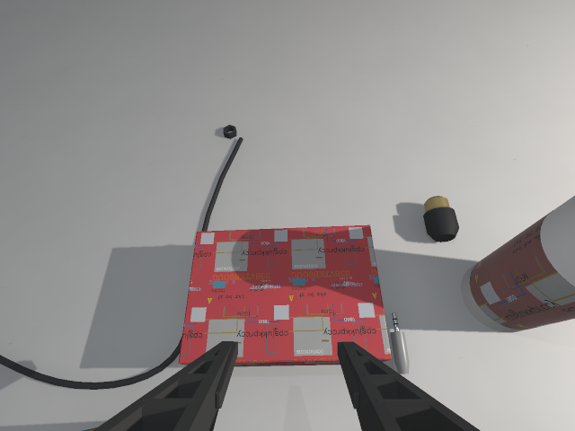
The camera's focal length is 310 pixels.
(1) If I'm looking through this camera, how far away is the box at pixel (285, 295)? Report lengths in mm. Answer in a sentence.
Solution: The distance between the lens and the box at pixel (285, 295) is 193 millimeters.
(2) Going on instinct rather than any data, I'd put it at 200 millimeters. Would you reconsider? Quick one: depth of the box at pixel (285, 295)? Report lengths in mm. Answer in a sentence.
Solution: Along the camera's viewing axis, the box at pixel (285, 295) is 193 millimeters out.
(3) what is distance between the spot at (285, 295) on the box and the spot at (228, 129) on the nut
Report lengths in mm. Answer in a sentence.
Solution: The segment joining the spot at (285, 295) on the box and the spot at (228, 129) on the nut has a length of 208 millimeters.
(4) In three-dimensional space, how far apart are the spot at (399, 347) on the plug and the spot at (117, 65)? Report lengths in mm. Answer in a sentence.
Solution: From the spot at (399, 347) on the plug to the spot at (117, 65) it is 453 millimeters.
